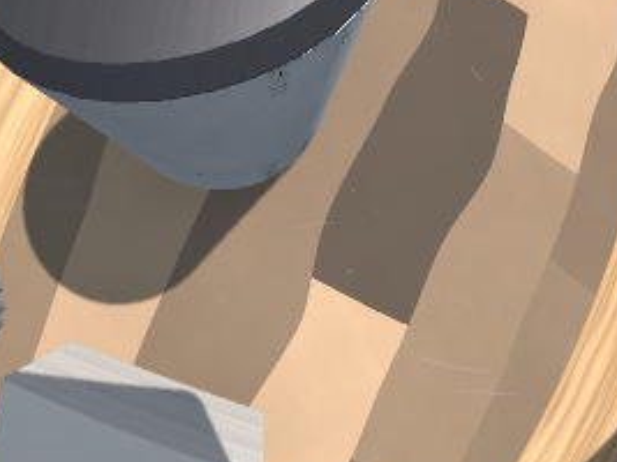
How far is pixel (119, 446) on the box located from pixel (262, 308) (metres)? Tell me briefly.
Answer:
0.073 metres
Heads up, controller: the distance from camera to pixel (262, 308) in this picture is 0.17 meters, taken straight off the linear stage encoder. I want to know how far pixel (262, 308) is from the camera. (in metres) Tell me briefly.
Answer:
Based on your figure, 0.17 metres.
